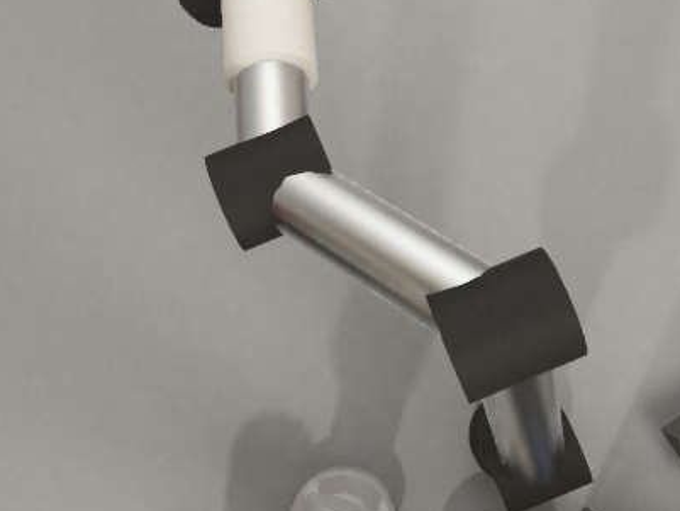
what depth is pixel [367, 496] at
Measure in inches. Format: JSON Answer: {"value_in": 41}
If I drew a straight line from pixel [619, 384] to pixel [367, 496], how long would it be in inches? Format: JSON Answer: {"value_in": 9.6}
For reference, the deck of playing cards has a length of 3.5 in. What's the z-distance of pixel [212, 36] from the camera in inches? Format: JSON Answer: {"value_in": 43.3}
